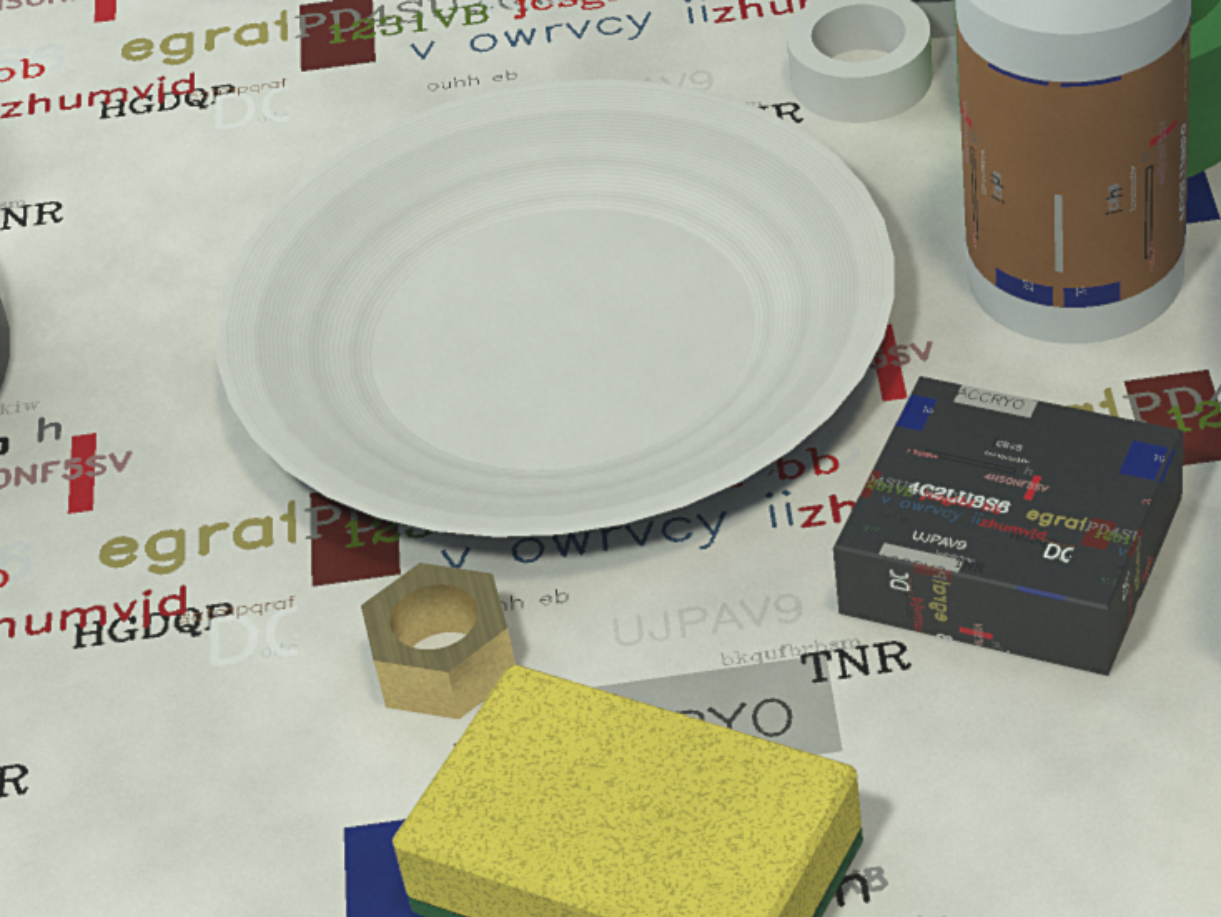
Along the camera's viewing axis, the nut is 0.89 metres out.
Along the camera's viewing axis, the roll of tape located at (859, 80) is 1.03 metres out.
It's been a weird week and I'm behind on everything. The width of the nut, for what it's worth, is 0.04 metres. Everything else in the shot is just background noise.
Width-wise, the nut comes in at 0.04 metres.
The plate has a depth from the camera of 1.04 metres.
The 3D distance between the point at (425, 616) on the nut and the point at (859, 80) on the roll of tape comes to 0.27 metres.
